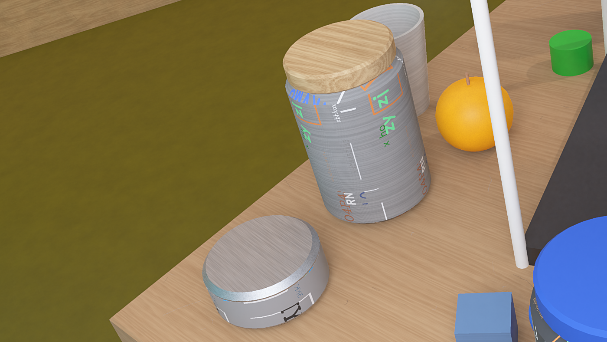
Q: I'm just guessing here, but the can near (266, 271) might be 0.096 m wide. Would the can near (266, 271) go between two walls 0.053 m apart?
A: no
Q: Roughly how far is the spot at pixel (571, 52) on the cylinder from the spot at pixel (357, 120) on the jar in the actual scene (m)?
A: 0.236
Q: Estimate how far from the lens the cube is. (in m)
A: 0.465
